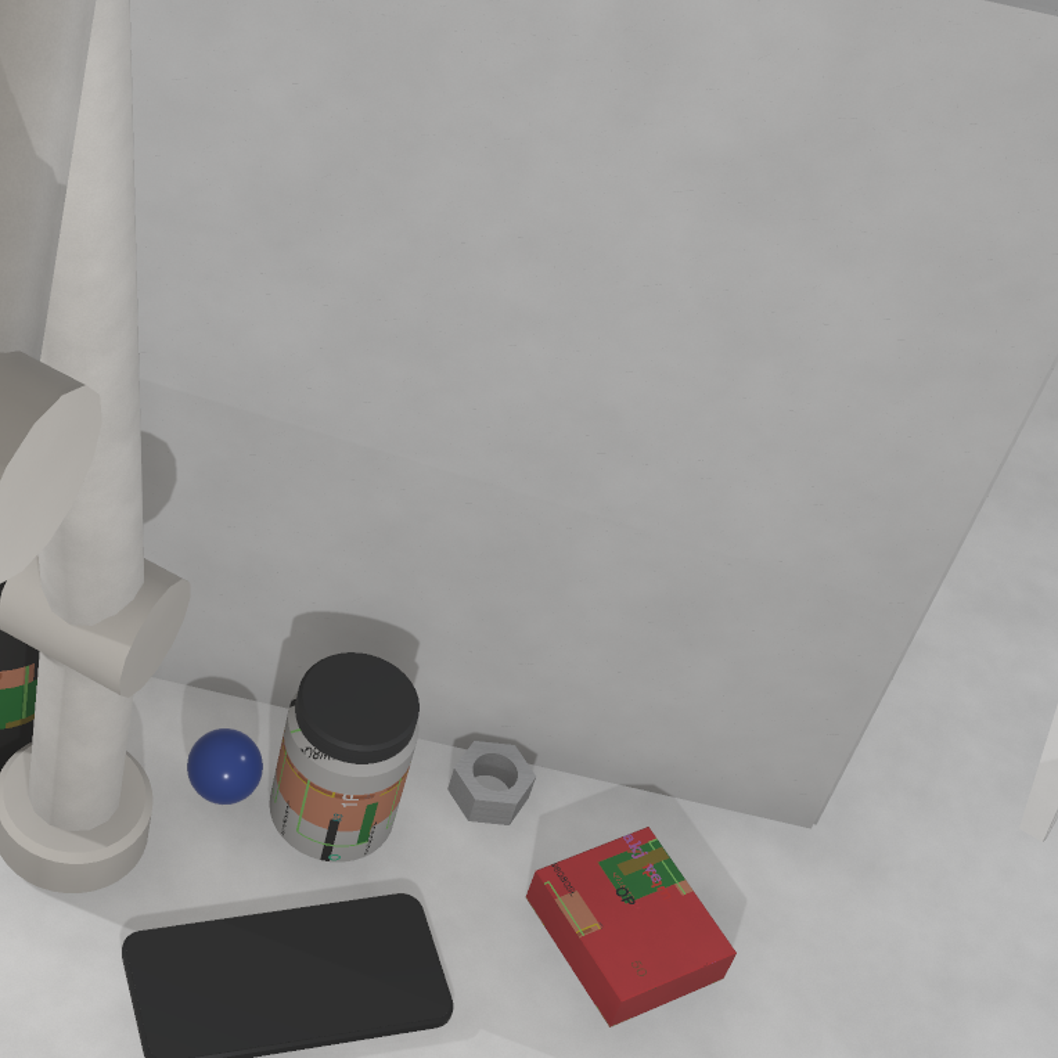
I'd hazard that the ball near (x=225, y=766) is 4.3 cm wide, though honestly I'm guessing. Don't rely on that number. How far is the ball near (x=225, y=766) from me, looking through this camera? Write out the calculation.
Actual span ≈ 3.9 cm
Opposite edges: (187, 766), (262, 766)
Apparent span = 262 − 187 = 75 px
Focal length ≈ 2370 px
Depth = focal length × actual span ÷ apparent span = 2370 × 3.9 ÷ 75 = 123.2 cm
